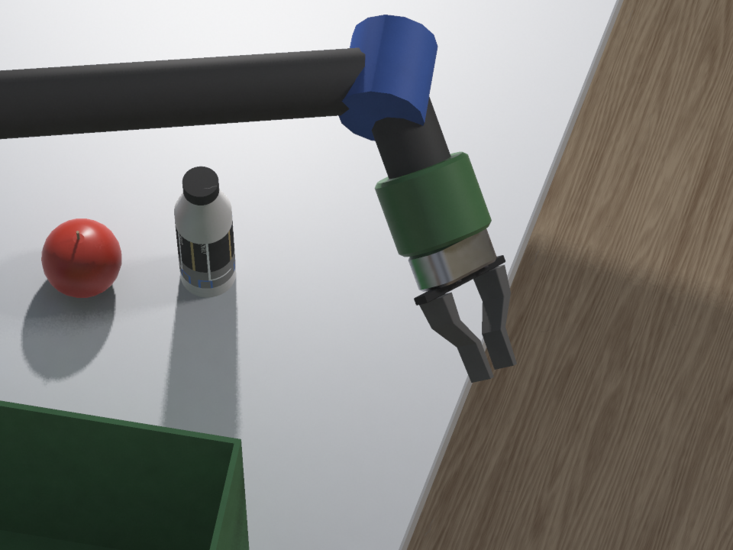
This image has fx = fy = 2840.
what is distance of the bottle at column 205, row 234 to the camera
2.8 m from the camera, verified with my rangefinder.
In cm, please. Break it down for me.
Distance from the camera = 280.0 cm (as stated)
There's nothing to calculate: the depth is 280.0 cm.
